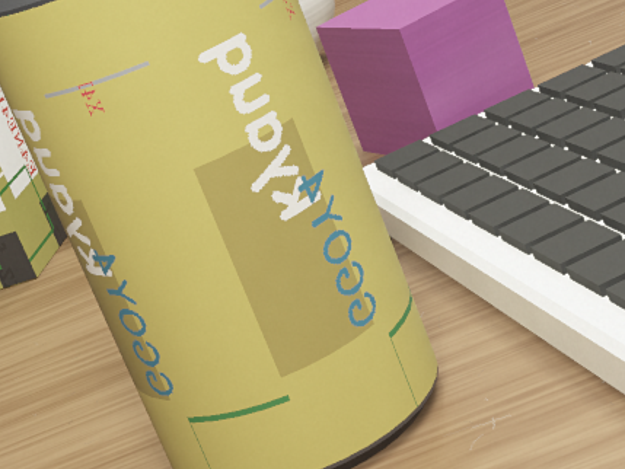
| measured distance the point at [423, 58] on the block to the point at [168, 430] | 7.4 in |
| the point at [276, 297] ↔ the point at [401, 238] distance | 5 in |
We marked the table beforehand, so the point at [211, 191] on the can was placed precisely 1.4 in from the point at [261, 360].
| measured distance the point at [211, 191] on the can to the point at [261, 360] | 1.4 in |
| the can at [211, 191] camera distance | 11.4 in |
